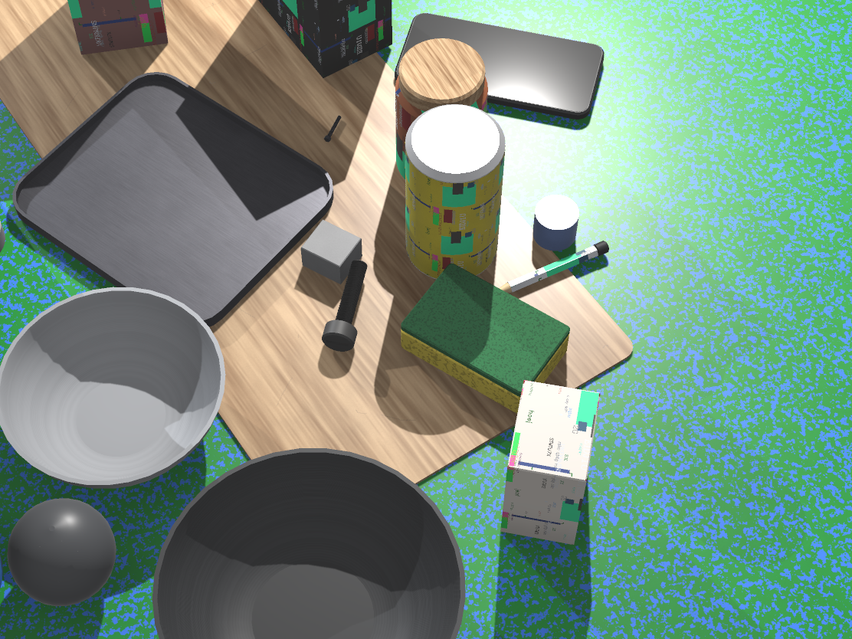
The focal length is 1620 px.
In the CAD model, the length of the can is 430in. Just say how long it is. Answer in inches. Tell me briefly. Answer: It looks closer to 4.5in, so I'd double-check that 430in.
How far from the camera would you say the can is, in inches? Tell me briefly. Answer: 41.5in, roughly.
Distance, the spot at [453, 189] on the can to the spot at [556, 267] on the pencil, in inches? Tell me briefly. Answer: Somewhere around 5in.
